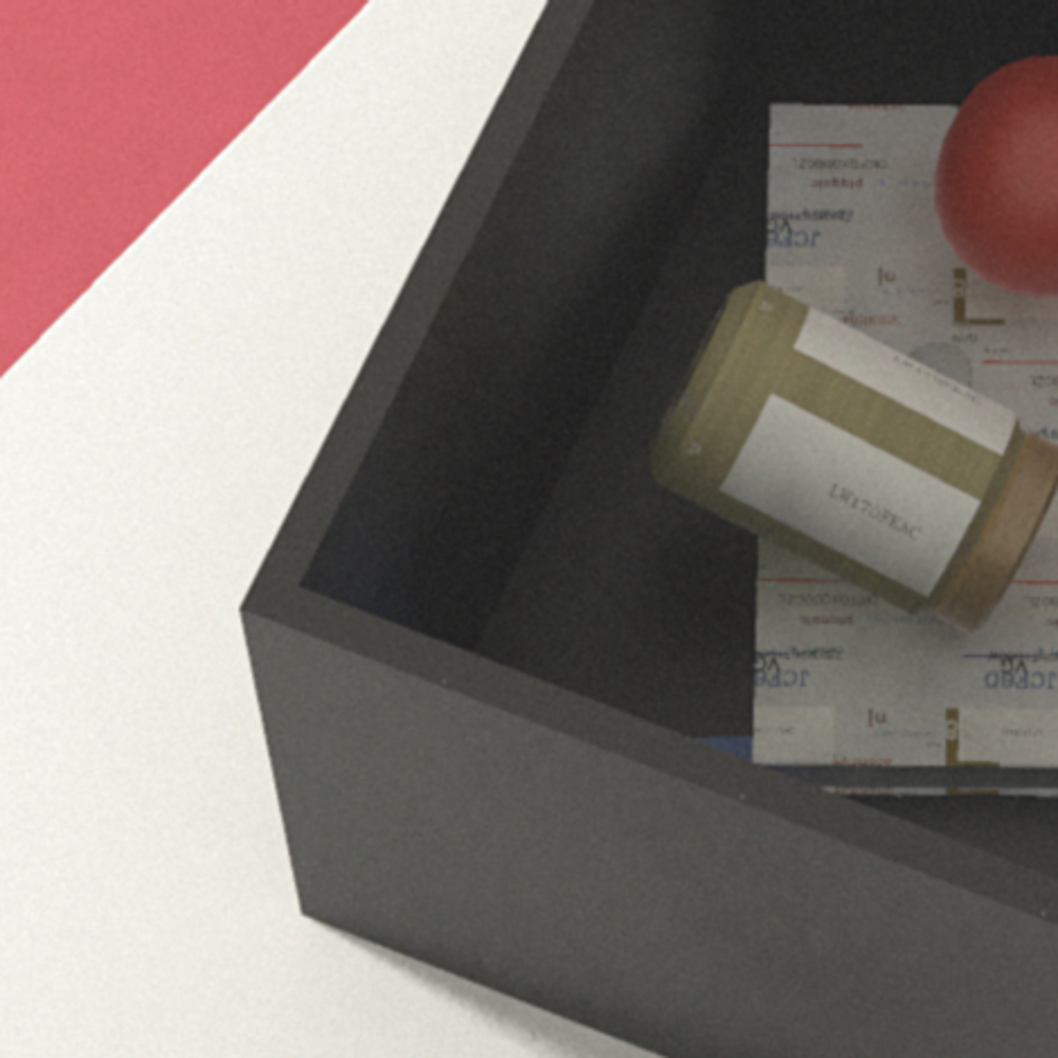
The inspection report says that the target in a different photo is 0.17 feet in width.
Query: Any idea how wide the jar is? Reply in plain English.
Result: Maybe 0.2 feet.
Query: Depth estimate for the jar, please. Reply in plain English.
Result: The camera is 8.5 feet from the jar.
